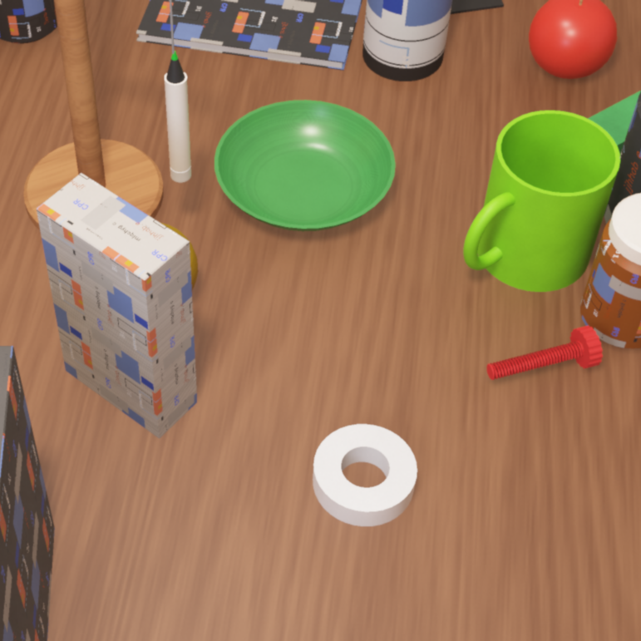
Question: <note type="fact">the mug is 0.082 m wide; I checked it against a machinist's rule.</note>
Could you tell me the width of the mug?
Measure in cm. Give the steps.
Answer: True span ≈ 8.2 cm (as stated)
So the width is 8.2 cm.
